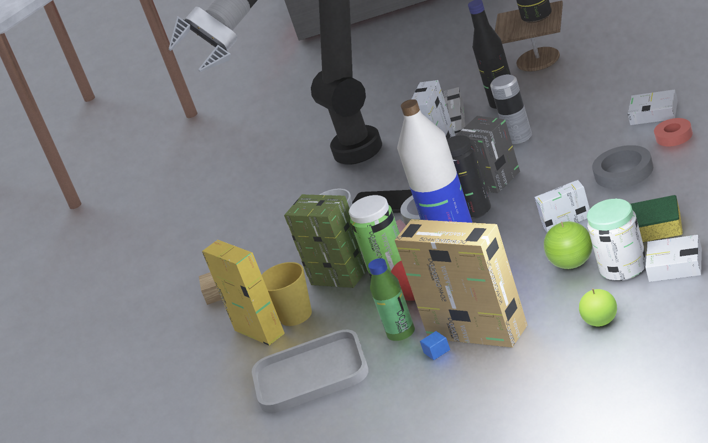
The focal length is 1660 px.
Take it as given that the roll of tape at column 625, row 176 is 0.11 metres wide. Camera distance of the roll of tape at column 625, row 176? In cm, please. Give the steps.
True size = 11.0 cm (as stated)
Edges: (593, 174), (651, 159)
Apparent size = √((651 − 593)² + (174 − 159)²) = 60 px
Depth = focal length × true size ÷ apparent size = 1660 × 11.0 ÷ 60 = 304.3 cm
